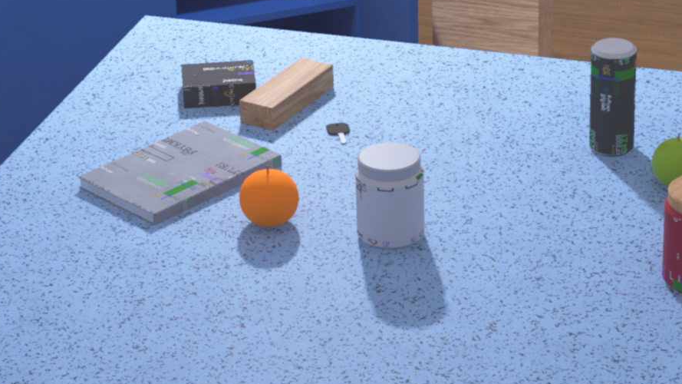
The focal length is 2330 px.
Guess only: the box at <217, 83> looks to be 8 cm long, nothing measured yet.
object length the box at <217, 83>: 9 cm
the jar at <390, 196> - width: 7 cm
